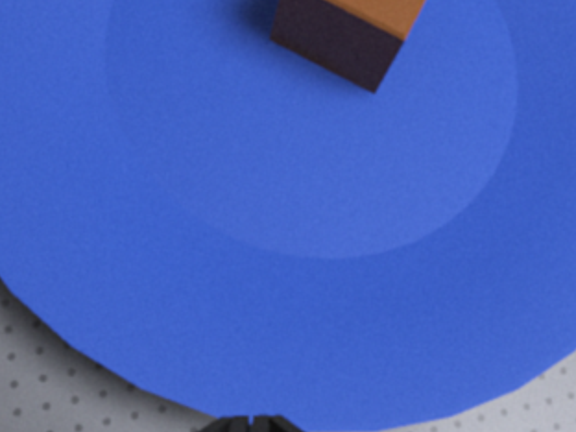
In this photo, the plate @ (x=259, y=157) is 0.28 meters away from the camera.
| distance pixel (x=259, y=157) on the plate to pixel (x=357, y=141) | 0.04 meters |
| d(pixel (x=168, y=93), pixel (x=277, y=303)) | 0.08 meters |
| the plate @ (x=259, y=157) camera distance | 0.28 meters |
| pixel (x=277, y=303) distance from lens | 0.26 meters |
